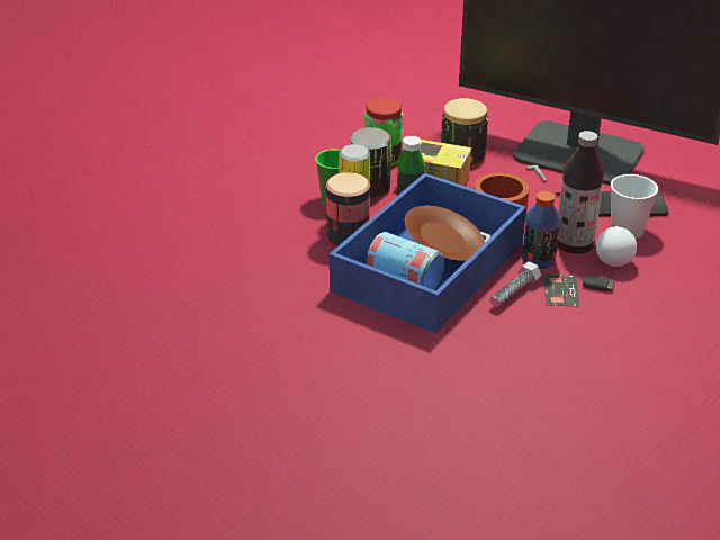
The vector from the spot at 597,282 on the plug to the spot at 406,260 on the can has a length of 1.1 ft.
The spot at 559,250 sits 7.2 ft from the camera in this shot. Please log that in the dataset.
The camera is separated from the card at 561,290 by 6.9 ft.
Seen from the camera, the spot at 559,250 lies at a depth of 7.2 ft.
